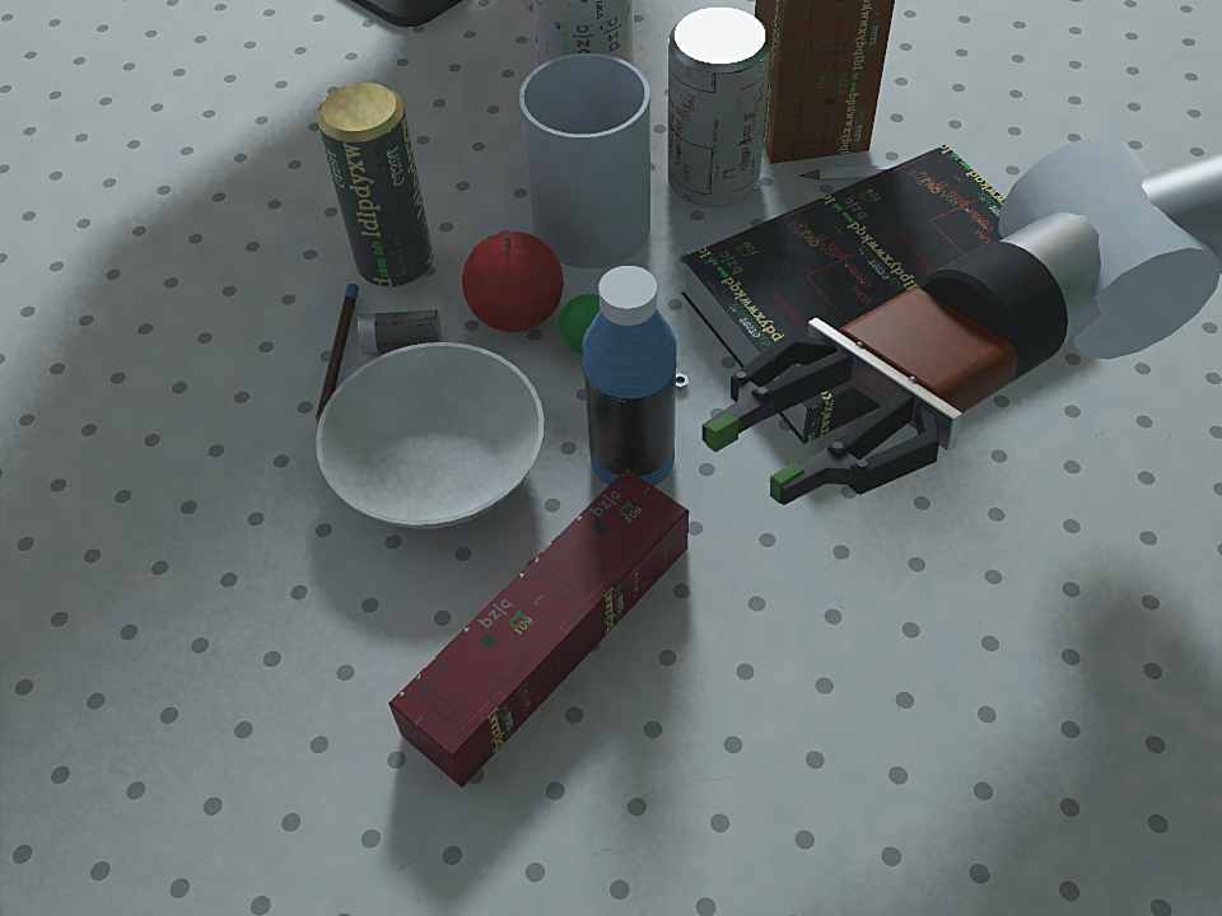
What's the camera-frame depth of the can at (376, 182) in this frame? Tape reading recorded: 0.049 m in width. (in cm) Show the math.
Real size = 4.9 cm (as stated)
Edges: (336, 193), (416, 177)
Size in pixels = √((416 - 336)² + (193 - 177)²) = 82 px
Focal length ≈ 1290 px
Depth = focal length × real size / size in pixels = 1290 × 4.9 / 82 = 77.1 cm
